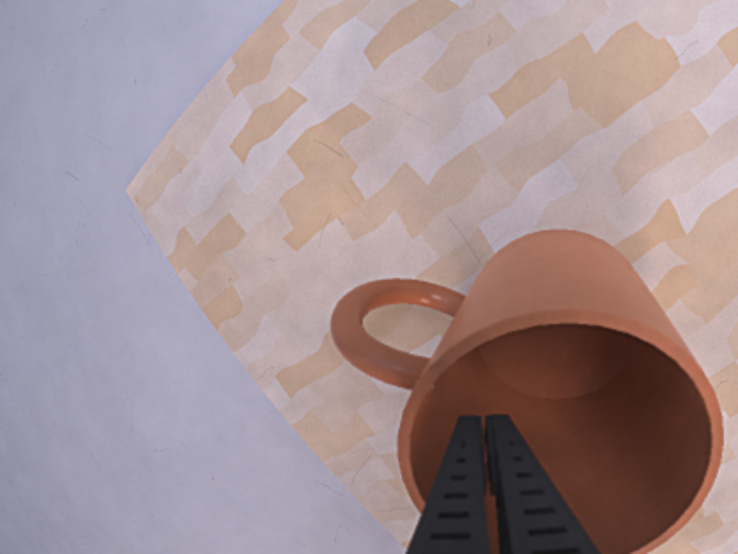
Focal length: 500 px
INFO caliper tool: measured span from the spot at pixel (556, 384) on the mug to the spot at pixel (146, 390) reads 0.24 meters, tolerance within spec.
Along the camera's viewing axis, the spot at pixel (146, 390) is 0.288 meters out.
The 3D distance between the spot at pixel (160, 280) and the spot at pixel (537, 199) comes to 0.199 meters.
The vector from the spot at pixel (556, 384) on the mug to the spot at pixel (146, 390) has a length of 0.24 meters.
